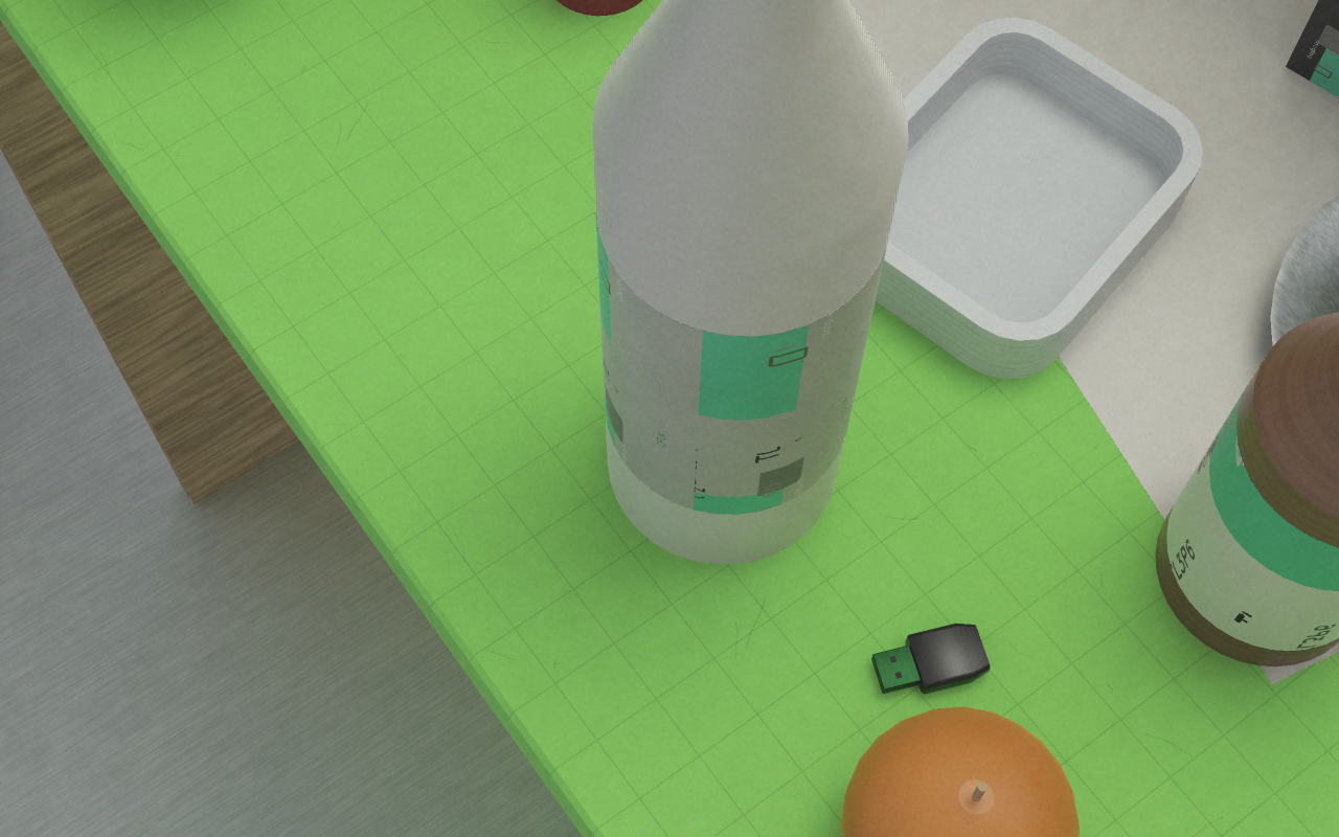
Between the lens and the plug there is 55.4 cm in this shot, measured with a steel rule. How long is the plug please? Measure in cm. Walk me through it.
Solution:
Depth ≈ 55.4 cm (given)
Edges: (877, 674), (984, 647)
Size in pixels = sqrt((984 - 877)^2 + (674 - 647)^2) = 110 px
Focal length ≈ 1860 px
Actual size = depth * size in pixels / focal length = 55.4 * 110 / 1860 = 3.3 cm
